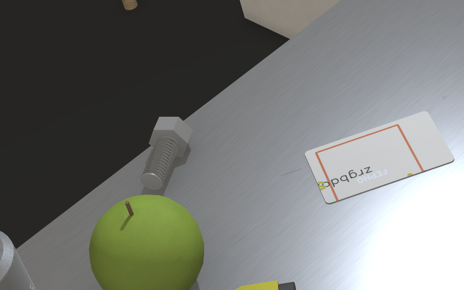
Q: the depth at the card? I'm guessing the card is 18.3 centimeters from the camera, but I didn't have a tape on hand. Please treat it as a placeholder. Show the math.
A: Physical span ≈ 8.6 cm
Opposite edges: (315, 178), (441, 135)
Span in pixels = √((441 - 315)² + (178 - 135)²) = 133 px
Focal length ≈ 1280 px
Distance from the camera = focal length × physical span / span in pixels = 1280 × 8.6 / 133 = 82.8 cm
